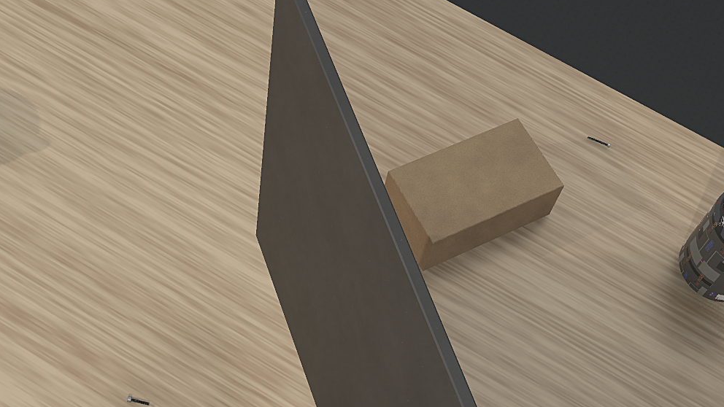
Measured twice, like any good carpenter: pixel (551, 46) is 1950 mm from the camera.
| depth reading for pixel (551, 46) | 1950 mm |
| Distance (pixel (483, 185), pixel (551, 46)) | 1056 mm |
